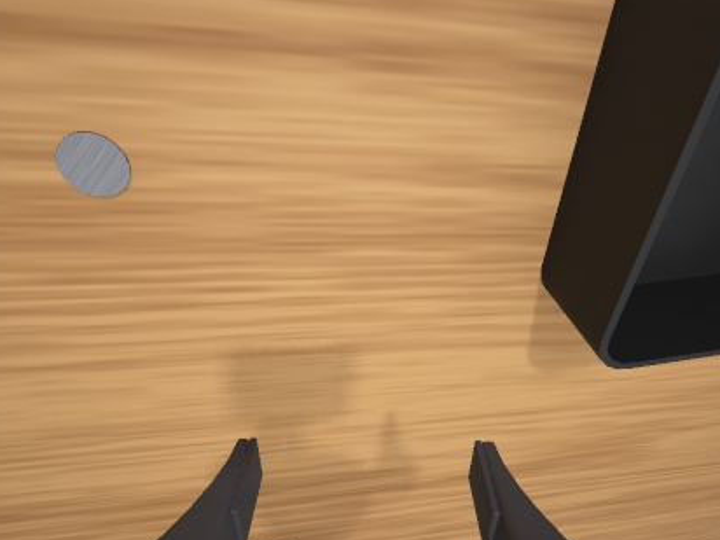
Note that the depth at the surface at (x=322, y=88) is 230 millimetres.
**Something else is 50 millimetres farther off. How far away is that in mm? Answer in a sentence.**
That would be 280 millimetres.

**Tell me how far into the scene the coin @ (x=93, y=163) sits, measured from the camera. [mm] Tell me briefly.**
229 millimetres.

